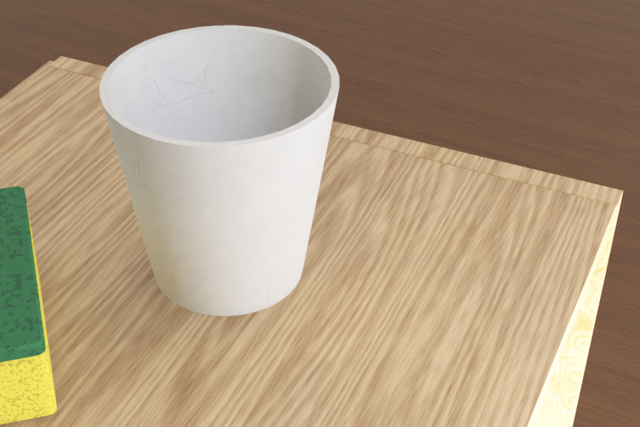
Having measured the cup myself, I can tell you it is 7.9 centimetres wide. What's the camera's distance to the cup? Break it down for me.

Physical span ≈ 7.9 cm (from the question)
Edges: (130, 197), (329, 136)
Span in pixels = √((329 − 130)² + (197 − 136)²) = 208 px
Focal length ≈ 1100 px
Distance from the camera = focal length × physical span ÷ span in pixels = 1100 × 7.9 ÷ 208 = 41.8 cm
